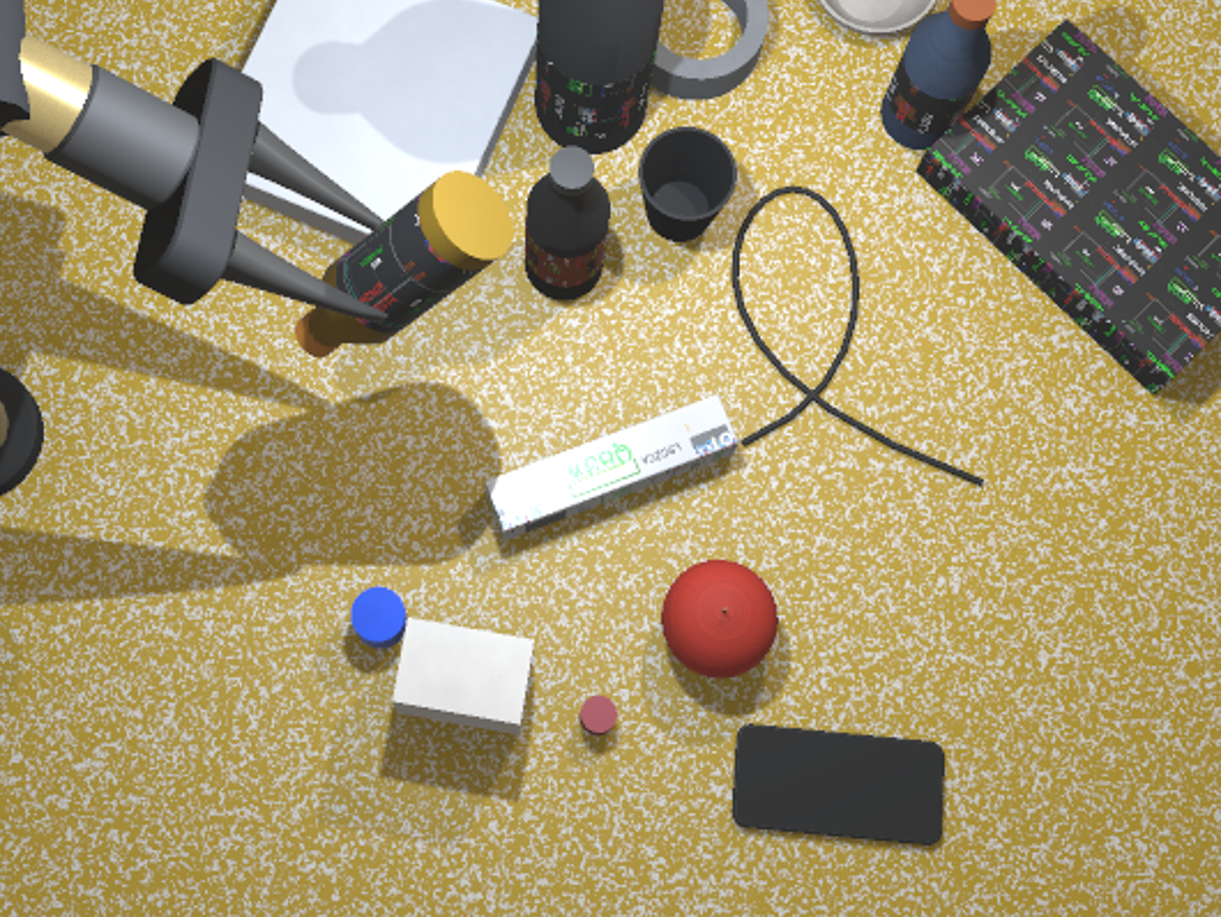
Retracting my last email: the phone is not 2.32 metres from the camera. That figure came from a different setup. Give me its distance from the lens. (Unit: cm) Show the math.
True size ≈ 14.5 cm
Endpoints: (737, 774), (943, 794)
Apparent size = √((943 − 737)² + (794 − 774)²) = 207 px
Focal length ≈ 2370 px
Distance = focal length × true size ÷ apparent size = 2370 × 14.5 ÷ 207 = 166.0 cm
